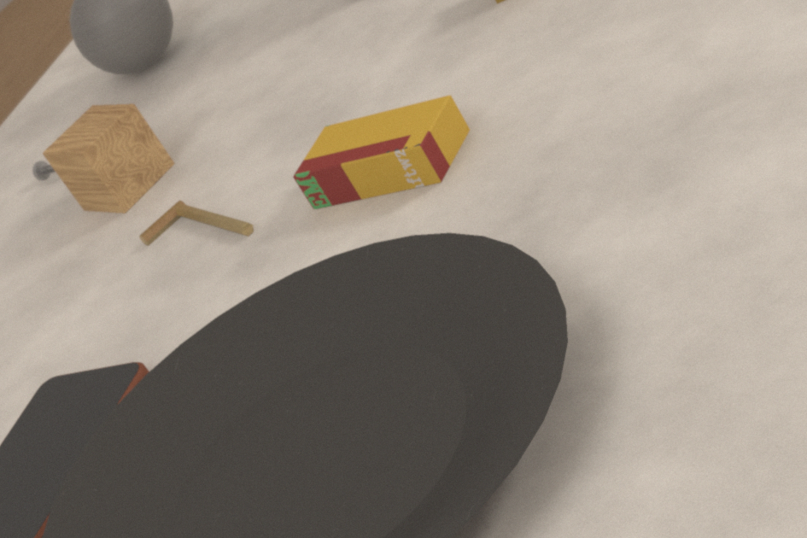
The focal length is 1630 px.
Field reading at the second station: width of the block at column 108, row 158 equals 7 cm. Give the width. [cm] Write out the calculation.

Physical size = 7.0 cm (as stated)
There's nothing to calculate: the width is 7.0 cm.
